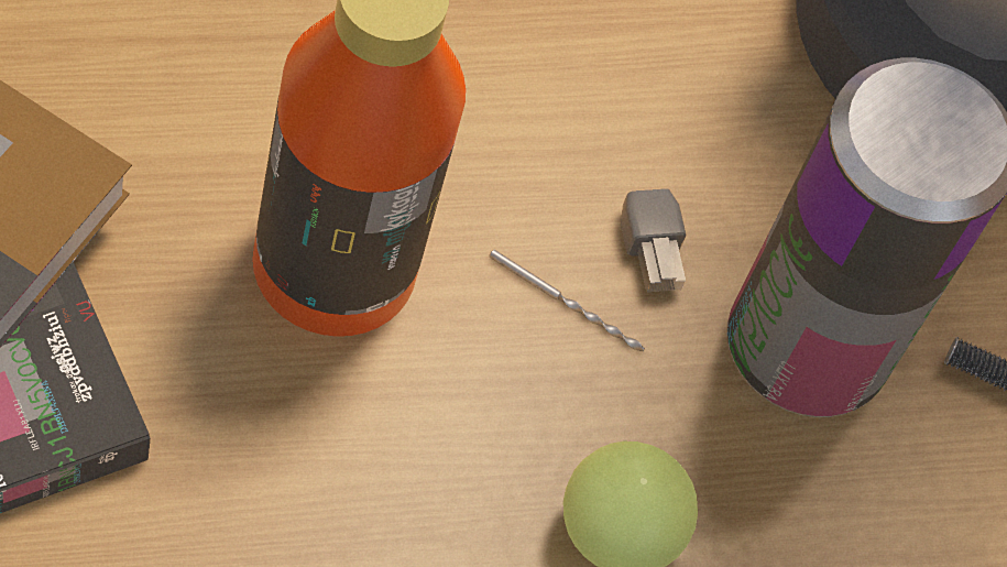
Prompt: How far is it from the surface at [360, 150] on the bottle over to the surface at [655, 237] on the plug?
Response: 0.148 metres

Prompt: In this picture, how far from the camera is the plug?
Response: 0.865 metres

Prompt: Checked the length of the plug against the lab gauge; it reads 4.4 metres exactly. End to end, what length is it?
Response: 4.4 metres can't be right. It looks like about 0.034 metres.

